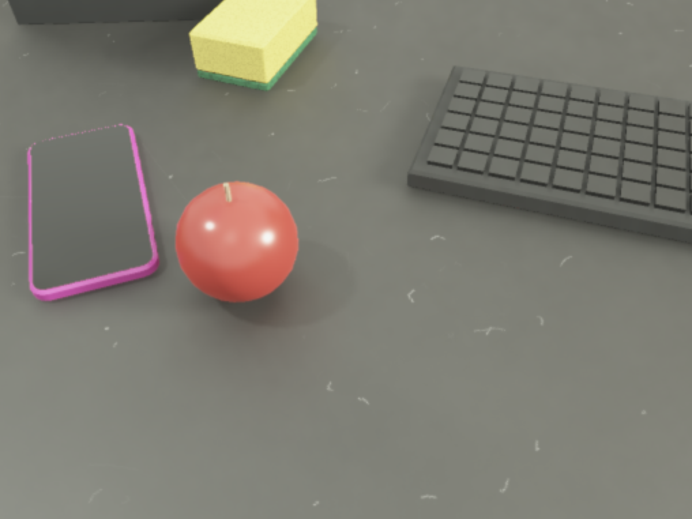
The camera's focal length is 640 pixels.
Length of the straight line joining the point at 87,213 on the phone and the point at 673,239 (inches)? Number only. 13.6
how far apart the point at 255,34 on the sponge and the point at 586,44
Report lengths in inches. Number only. 10.4
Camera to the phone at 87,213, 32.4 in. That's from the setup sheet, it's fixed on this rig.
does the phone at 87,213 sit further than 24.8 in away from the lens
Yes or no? Yes.
